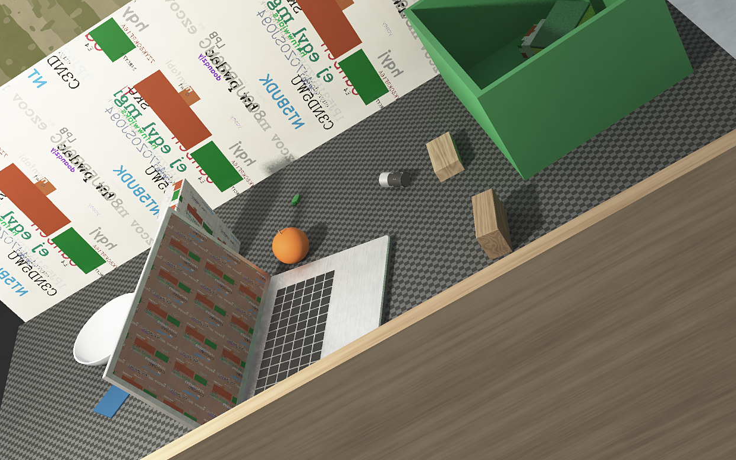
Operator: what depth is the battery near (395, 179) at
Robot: I'd estimate 162.1 centimeters.
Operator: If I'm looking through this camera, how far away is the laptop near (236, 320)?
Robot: That's 151.5 centimeters.
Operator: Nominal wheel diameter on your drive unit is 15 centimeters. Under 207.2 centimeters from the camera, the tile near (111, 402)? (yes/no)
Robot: Yes.
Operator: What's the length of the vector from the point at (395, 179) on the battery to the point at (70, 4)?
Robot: My estimate is 290.1 centimeters.
